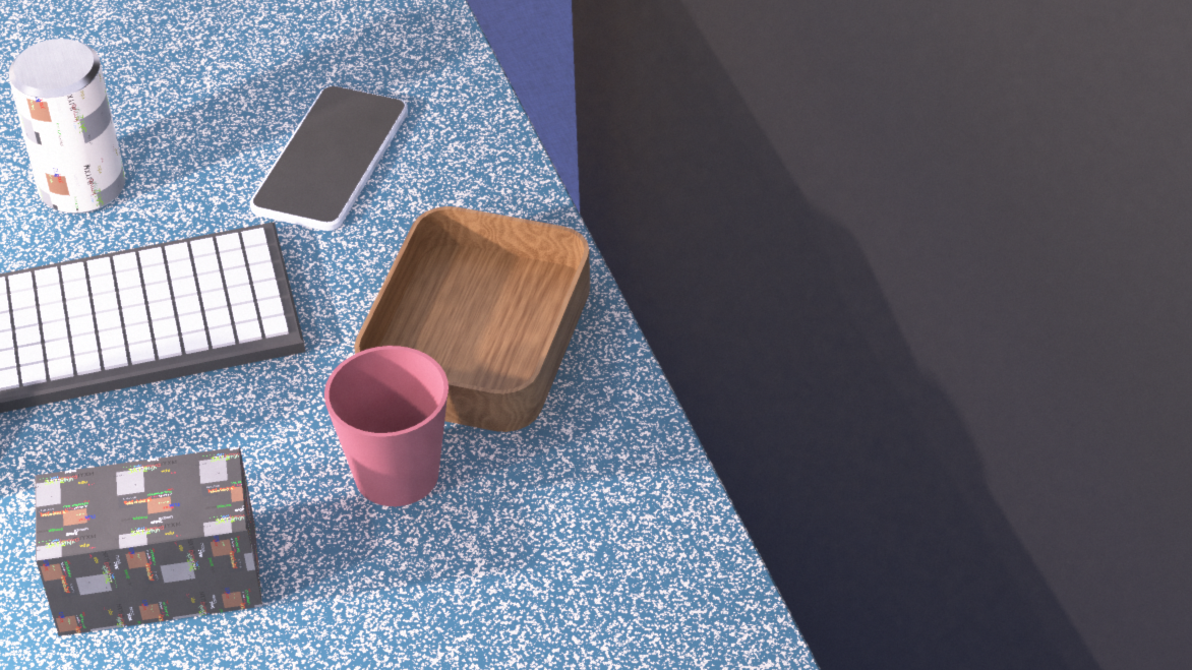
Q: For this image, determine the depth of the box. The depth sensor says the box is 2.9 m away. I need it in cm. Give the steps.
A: Distance = 290.0 cm (from the question)
So the depth is 290.0 cm.
